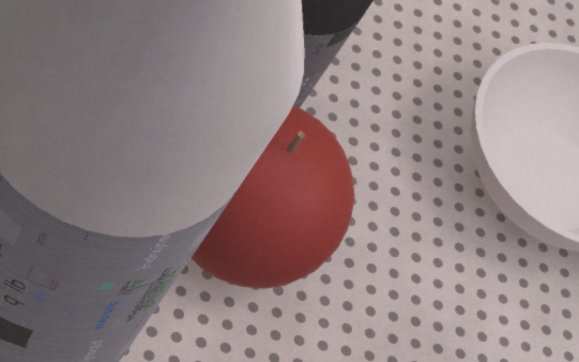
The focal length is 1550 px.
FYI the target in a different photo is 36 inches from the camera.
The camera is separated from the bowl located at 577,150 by 25.5 inches.
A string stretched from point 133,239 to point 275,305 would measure 7.4 inches.
